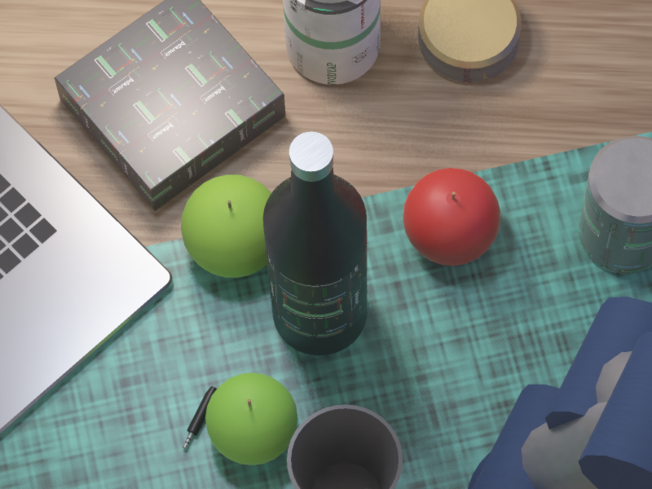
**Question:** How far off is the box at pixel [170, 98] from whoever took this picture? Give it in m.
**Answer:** about 1.96 m

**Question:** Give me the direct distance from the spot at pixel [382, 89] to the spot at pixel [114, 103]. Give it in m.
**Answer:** about 0.22 m

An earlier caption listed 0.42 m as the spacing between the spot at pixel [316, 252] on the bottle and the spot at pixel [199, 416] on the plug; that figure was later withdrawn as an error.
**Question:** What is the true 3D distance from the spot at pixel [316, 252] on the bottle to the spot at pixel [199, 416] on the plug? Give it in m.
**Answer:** about 0.22 m

